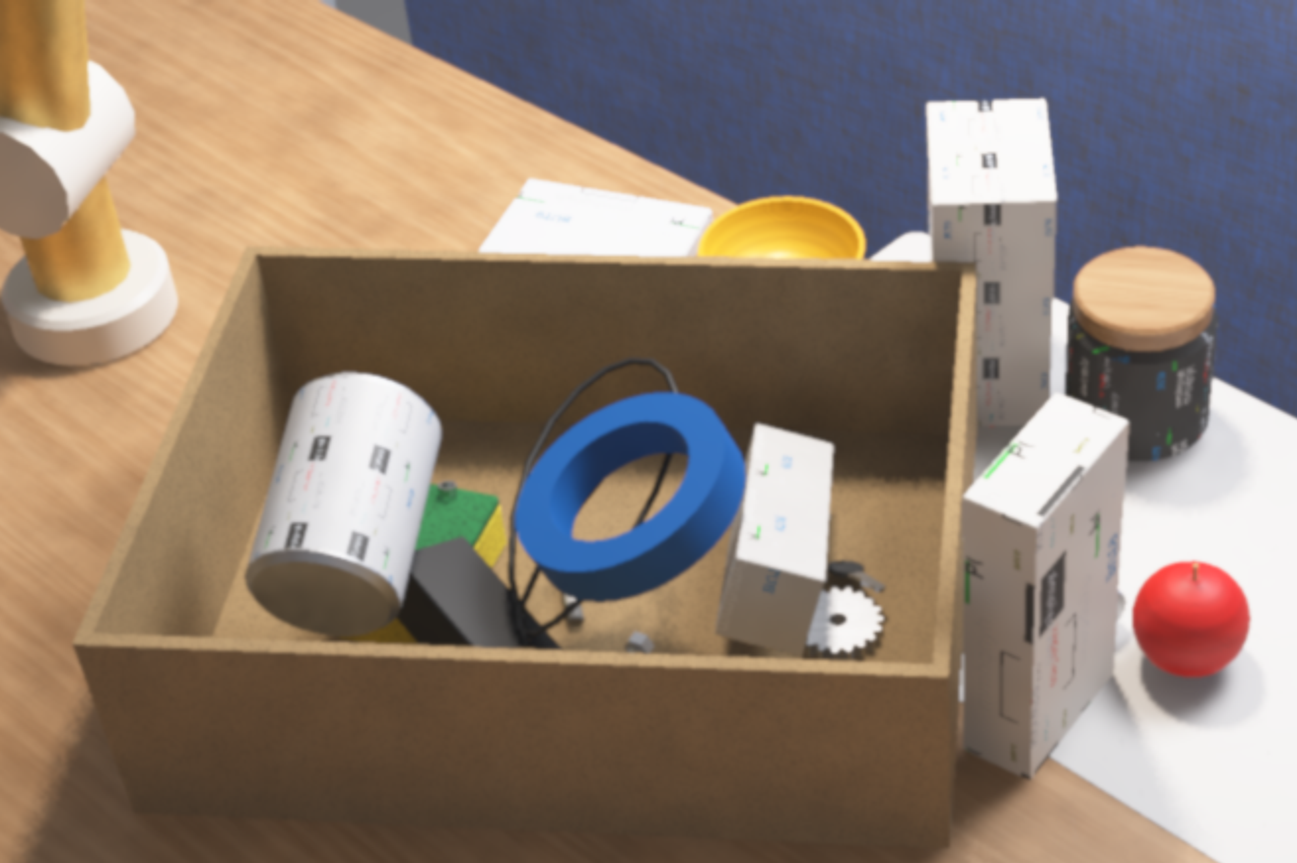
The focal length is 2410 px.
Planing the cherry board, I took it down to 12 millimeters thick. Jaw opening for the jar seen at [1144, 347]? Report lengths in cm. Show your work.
Depth ≈ 130.1 cm
Edge pixels: (1067, 352), (1213, 358)
Size in pixels = √((1213 − 1067)² + (358 − 352)²) = 146 px
True size = depth × size in pixels / focal length = 130.1 × 146 / 2410 = 7.9 cm
